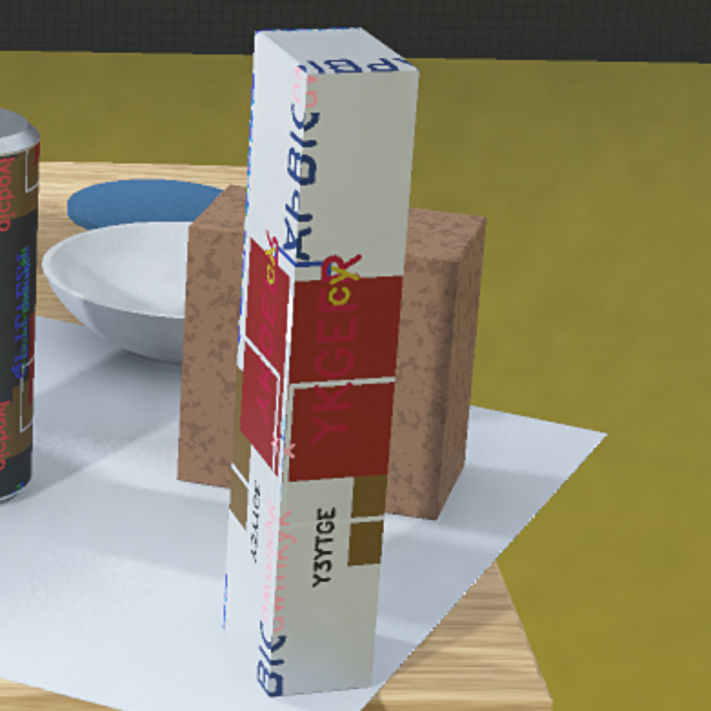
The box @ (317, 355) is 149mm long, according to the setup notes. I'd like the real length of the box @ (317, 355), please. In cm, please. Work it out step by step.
True span ≈ 14.9 cm (given)
So the length is 14.9 cm.
